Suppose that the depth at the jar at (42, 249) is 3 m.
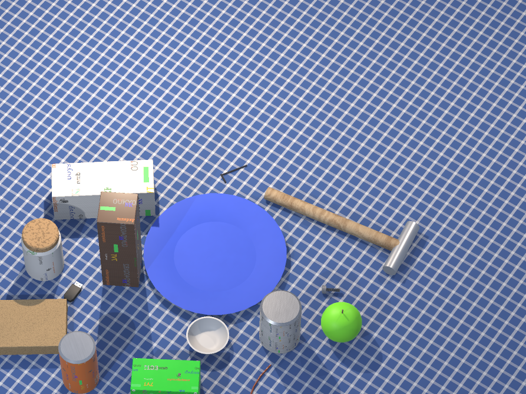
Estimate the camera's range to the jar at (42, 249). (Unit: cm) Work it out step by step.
Depth ≈ 300.0 cm (your figure)
Answer: 300.0 cm
